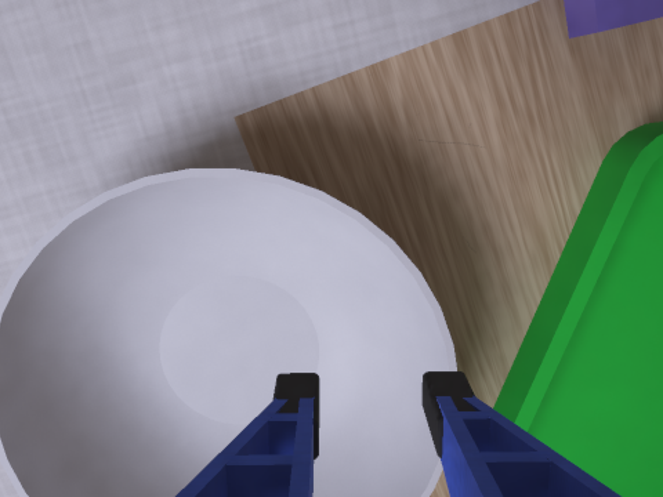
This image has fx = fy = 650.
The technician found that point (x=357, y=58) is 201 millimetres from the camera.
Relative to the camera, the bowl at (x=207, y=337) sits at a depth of 218 millimetres.
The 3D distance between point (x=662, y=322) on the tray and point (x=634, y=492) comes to 65 millimetres.
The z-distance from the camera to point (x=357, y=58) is 201 millimetres.
